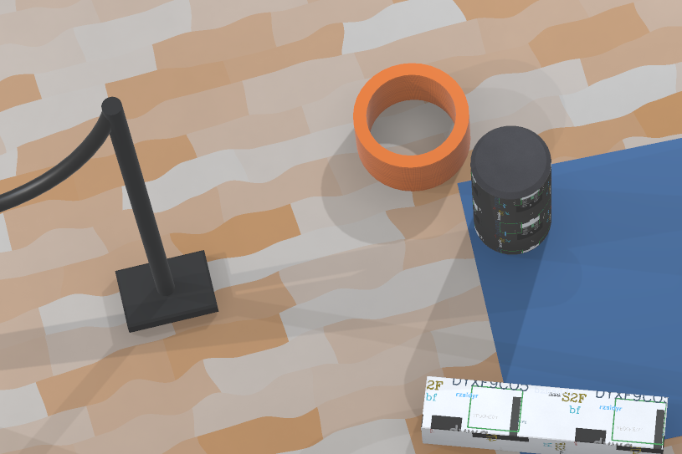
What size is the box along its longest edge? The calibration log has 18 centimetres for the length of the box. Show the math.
True span = 18.0 cm (given)
There's nothing to calculate: the length is 18.0 cm.
